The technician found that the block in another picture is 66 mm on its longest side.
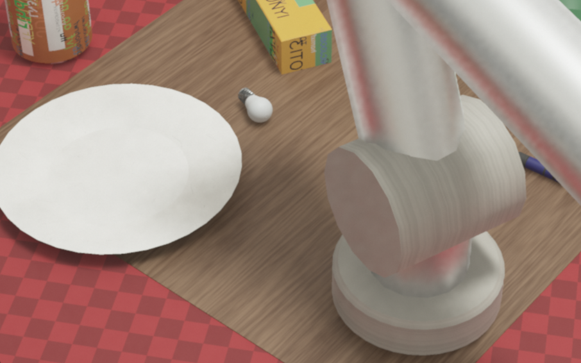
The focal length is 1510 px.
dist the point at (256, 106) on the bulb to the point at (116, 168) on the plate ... 125 mm
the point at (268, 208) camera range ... 1164 mm
